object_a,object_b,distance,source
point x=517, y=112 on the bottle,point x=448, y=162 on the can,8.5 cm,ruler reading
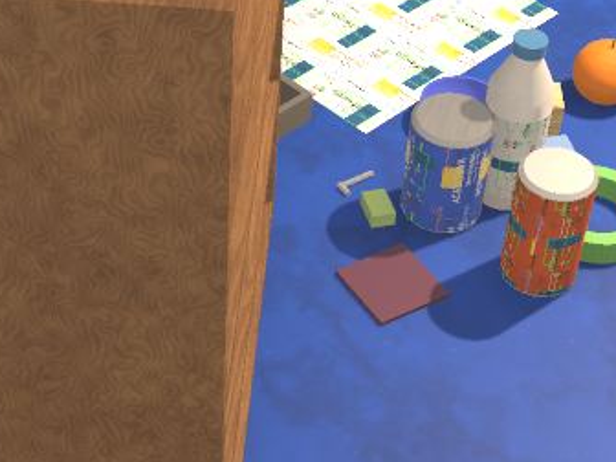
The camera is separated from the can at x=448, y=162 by 152.9 cm.
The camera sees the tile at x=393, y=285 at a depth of 153.9 cm.
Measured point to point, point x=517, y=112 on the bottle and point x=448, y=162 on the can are 8.5 cm apart.
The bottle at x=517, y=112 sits 154 cm from the camera.
